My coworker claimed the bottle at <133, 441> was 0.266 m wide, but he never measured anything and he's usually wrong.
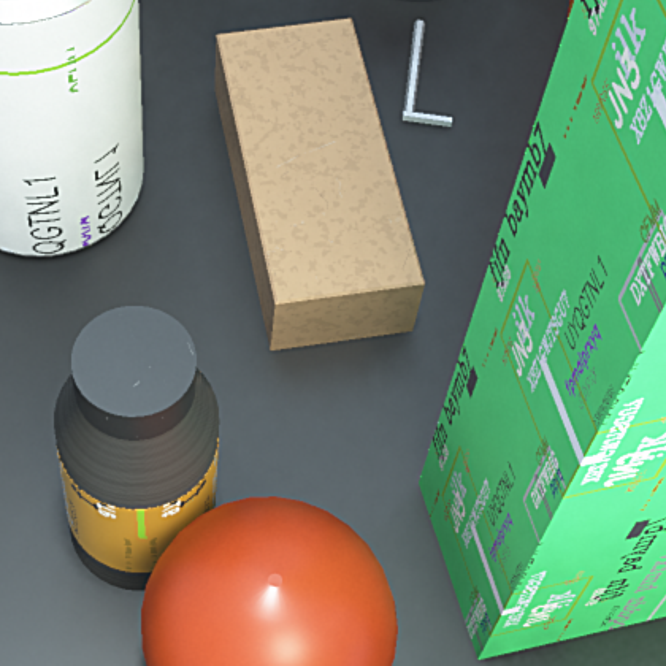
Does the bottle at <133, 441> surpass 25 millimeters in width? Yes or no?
yes
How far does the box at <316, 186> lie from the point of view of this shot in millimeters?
488 millimeters
